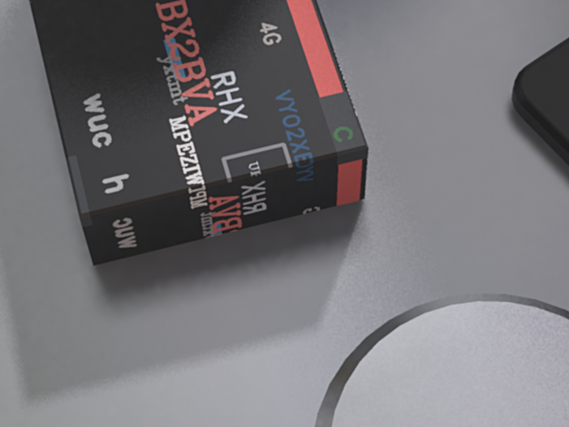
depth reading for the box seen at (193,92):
14.8 inches
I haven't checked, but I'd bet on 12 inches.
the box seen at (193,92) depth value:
14.8 inches
